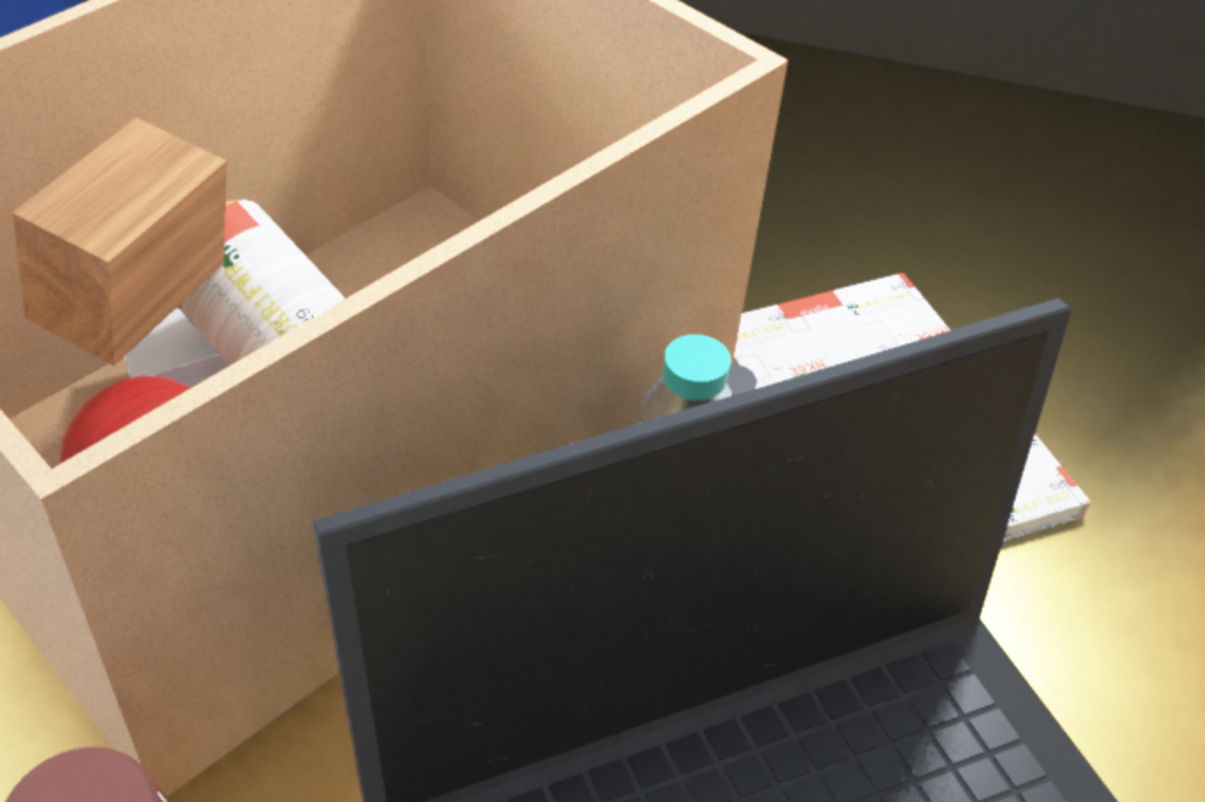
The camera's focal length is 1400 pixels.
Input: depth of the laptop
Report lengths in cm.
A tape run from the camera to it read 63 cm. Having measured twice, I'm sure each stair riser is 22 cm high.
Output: 63 cm
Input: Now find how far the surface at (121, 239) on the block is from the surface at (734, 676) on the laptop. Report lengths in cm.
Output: 33 cm
